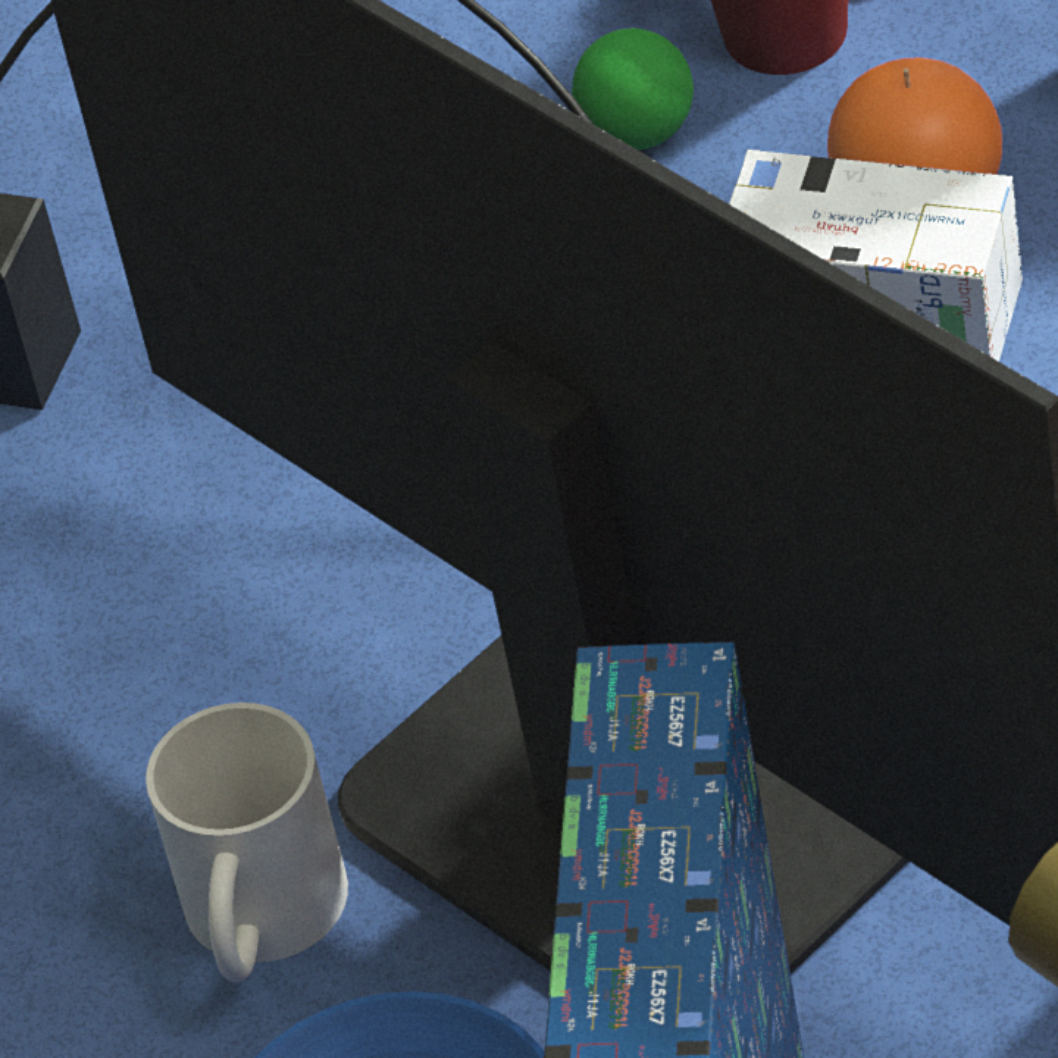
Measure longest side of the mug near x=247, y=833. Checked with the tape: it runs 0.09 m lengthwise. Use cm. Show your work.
Physical size ≈ 9.0 cm (your figure)
No estimate is needed, so the answer is 9.0 cm.
